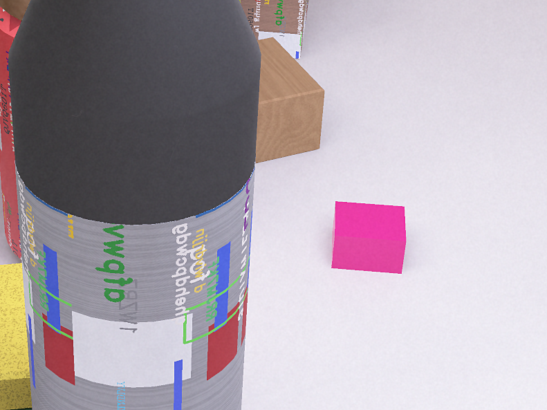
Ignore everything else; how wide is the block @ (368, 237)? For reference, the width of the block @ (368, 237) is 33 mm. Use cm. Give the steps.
True size = 3.3 cm, as given
There's nothing to calculate: the width is 3.3 cm.
